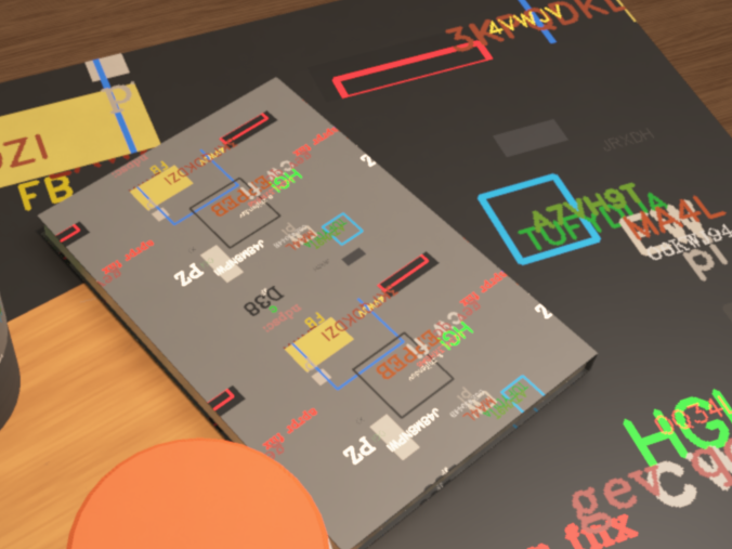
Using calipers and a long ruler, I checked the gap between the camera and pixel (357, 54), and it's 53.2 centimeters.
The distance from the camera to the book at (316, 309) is 43.3 centimeters.
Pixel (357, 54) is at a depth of 53.2 centimeters.
